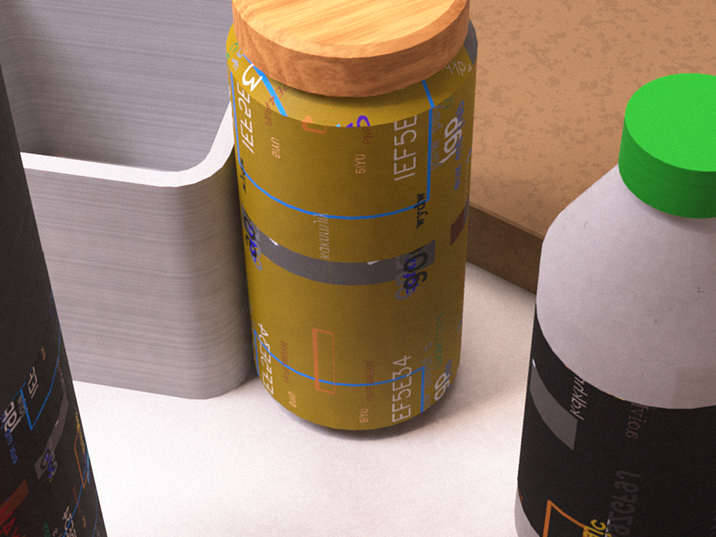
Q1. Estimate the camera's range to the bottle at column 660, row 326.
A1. 0.331m

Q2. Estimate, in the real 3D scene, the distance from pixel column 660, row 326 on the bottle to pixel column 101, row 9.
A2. 0.217m

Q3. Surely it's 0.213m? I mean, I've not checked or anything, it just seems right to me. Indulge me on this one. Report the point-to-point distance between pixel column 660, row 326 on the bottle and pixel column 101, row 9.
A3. 0.217m

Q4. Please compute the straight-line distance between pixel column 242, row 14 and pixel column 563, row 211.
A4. 0.085m

